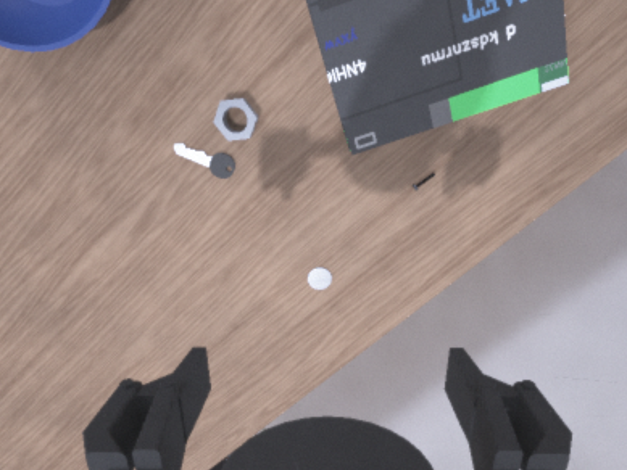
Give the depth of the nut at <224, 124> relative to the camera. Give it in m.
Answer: 0.284
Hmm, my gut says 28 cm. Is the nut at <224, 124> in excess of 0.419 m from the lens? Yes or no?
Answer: no
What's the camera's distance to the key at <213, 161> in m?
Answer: 0.3
